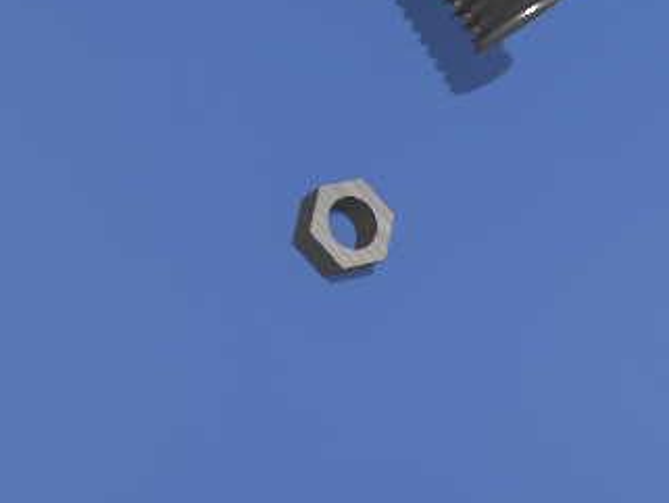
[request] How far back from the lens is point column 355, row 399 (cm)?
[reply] about 13.8 centimetres
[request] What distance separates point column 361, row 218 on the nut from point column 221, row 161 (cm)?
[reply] about 2.3 centimetres
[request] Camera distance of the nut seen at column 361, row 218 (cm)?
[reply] about 14.2 centimetres
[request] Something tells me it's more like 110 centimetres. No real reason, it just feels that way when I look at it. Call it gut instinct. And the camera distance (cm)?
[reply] about 14.2 centimetres
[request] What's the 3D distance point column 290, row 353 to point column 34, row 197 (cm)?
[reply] about 4.4 centimetres
